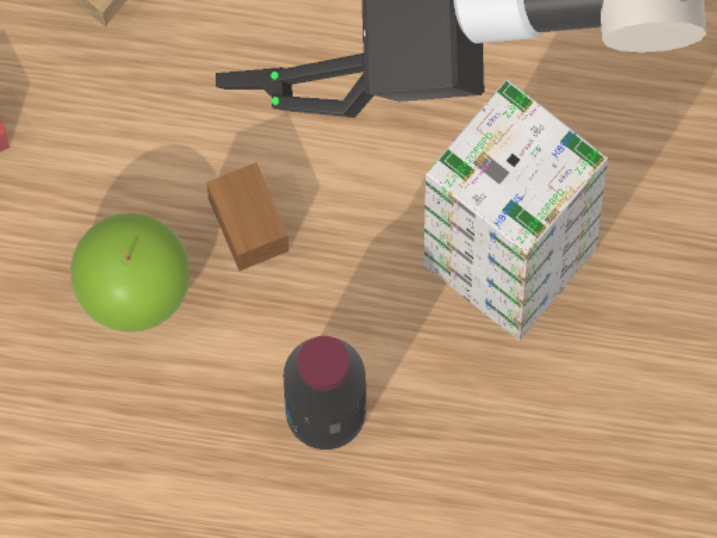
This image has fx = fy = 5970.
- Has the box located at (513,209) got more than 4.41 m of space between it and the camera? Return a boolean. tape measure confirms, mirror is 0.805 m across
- false
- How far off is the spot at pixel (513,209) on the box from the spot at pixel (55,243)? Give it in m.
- 0.35 m
